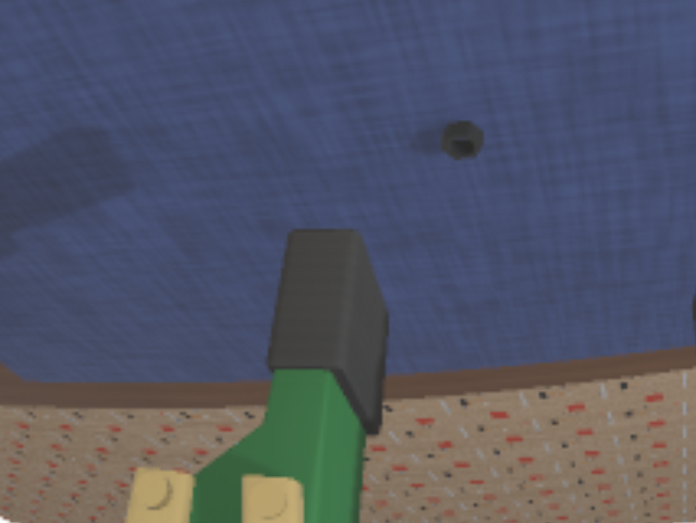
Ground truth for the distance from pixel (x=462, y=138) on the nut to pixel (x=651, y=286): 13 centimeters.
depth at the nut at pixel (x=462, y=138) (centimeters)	24.8
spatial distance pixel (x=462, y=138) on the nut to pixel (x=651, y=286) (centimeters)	13
